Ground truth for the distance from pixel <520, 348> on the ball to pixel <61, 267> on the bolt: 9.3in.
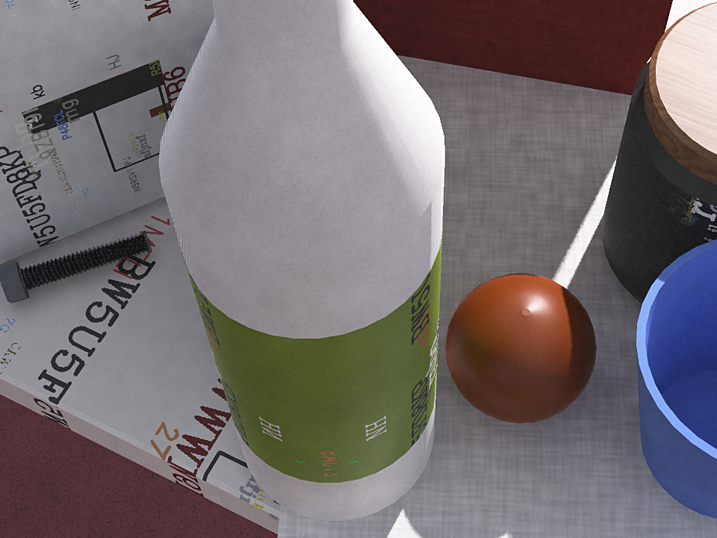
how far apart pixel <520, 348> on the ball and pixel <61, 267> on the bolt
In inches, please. 9.3in
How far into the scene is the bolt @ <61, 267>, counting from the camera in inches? 24.6in
